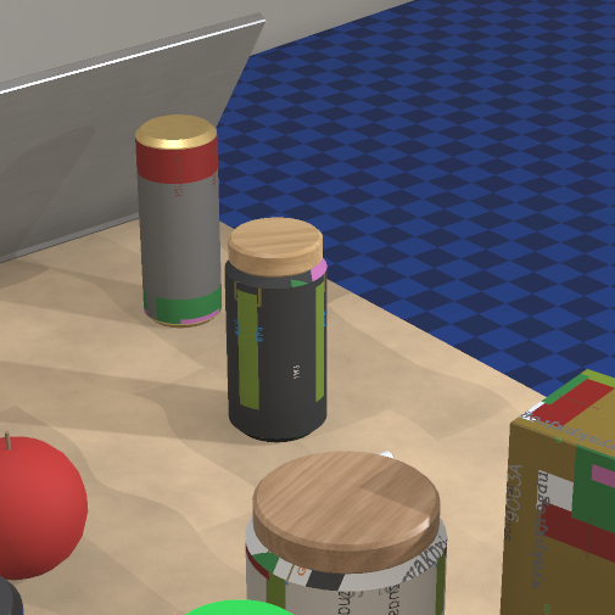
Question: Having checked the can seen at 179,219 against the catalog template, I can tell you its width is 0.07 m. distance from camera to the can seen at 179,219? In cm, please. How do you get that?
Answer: Real size = 7.0 cm (from the question)
Edges: (140, 222), (218, 219)
Size in the image = √((218 − 140)² + (222 − 219)²) = 78 px
Focal length ≈ 2010 px
Depth = focal length × real size ÷ size in the image = 2010 × 7.0 ÷ 78 = 180.4 cm
